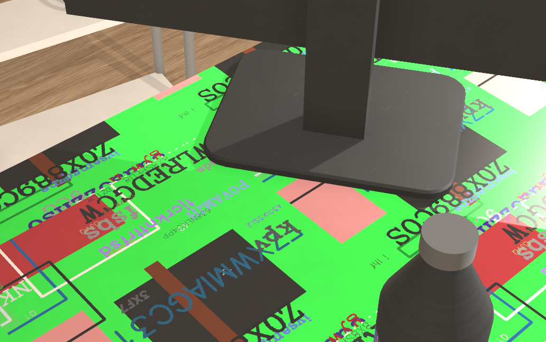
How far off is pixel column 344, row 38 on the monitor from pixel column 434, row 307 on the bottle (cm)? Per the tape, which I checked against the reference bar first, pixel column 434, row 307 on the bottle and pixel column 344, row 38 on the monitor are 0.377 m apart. From what you told me, 37.7 cm.
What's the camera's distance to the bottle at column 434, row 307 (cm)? Depth: 59.3 cm.
